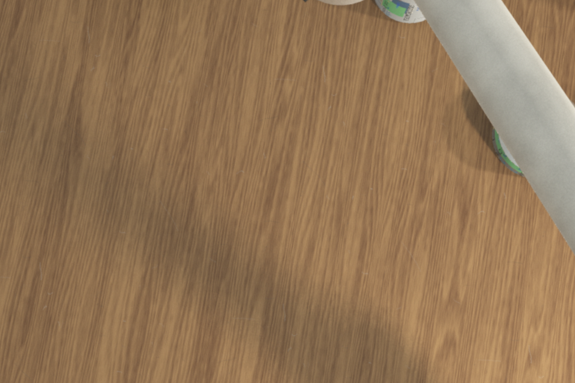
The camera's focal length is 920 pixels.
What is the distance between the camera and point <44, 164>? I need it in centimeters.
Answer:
92
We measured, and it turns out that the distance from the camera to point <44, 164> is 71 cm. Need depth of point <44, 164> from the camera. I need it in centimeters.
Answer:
71
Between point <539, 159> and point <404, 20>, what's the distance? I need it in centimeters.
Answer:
37.8
